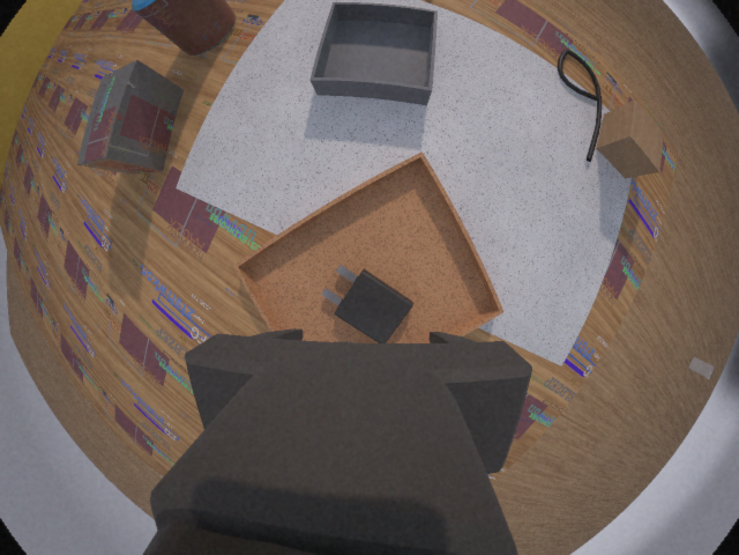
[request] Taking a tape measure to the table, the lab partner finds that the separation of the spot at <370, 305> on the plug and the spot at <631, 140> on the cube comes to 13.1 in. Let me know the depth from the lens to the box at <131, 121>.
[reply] 6.9 in
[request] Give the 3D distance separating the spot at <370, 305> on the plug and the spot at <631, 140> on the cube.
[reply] 13.1 in
